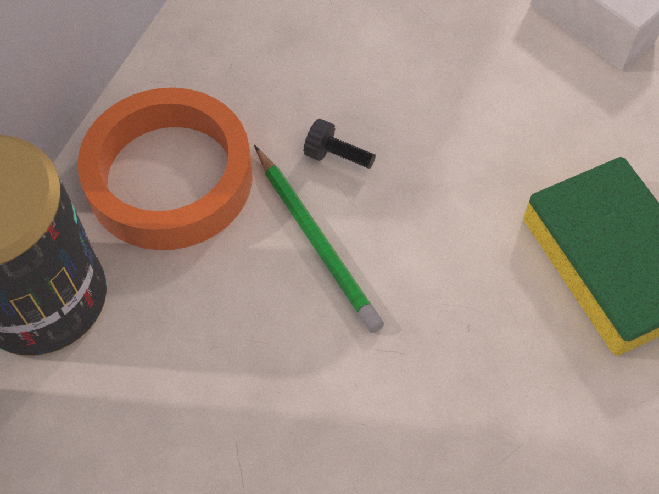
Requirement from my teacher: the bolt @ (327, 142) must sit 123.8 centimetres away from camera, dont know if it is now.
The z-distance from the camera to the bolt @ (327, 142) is 55.5 centimetres.
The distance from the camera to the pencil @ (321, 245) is 52.9 centimetres.
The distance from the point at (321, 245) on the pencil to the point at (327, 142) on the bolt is 6.7 centimetres.
